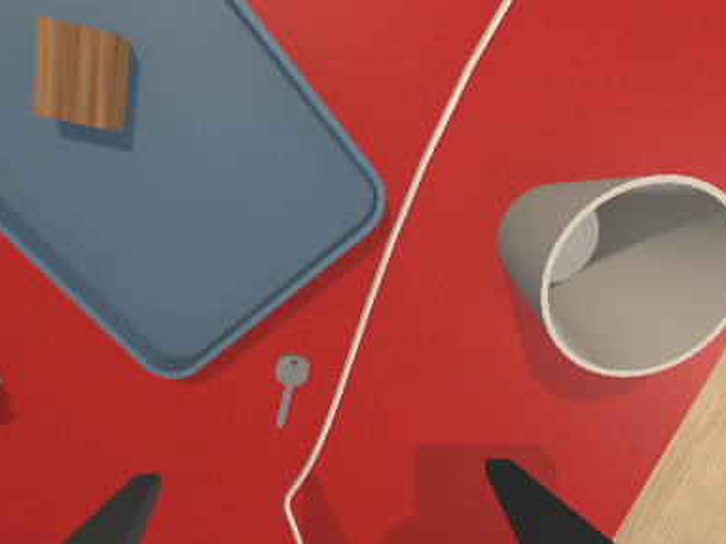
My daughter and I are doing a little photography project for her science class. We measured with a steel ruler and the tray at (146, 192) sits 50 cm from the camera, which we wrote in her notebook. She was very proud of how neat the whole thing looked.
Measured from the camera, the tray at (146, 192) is 50 cm away.
